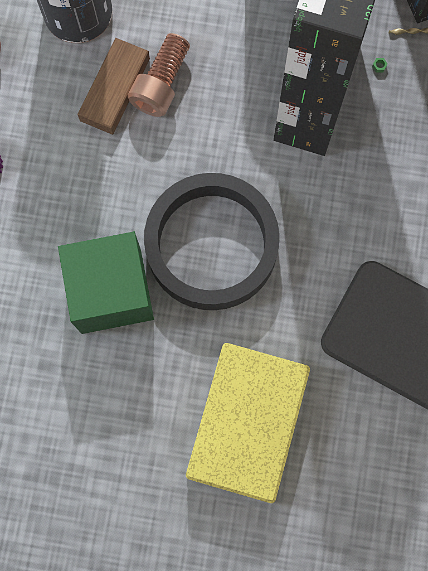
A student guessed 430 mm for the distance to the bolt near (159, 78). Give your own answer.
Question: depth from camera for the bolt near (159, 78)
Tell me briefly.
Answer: The bolt near (159, 78) sits 681 mm from the camera.

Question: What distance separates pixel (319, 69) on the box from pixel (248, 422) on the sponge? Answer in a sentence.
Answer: A straight line from pixel (319, 69) on the box to pixel (248, 422) on the sponge would be 235 mm long.

